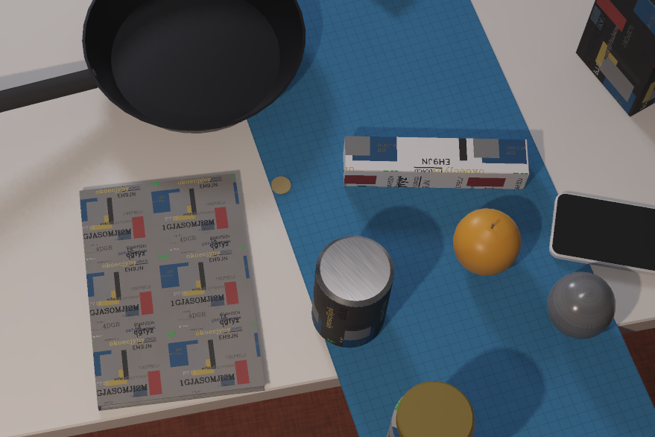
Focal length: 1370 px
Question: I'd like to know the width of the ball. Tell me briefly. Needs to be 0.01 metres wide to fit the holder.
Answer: The ball: about 0.06 metres.

